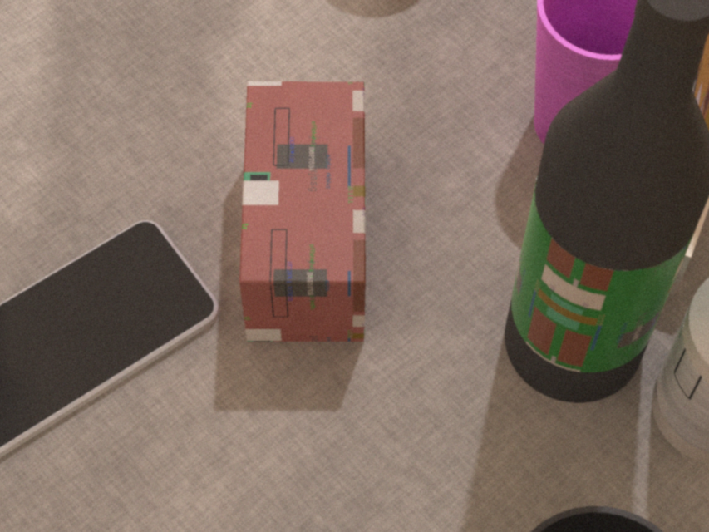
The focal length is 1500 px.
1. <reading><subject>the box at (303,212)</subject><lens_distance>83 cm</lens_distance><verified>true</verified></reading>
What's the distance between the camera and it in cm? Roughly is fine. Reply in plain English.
The box at (303,212) has a depth from the camera of 83 cm.
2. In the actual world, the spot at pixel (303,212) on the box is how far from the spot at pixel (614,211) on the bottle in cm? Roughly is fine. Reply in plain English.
From the spot at pixel (303,212) on the box to the spot at pixel (614,211) on the bottle it is 21 cm.
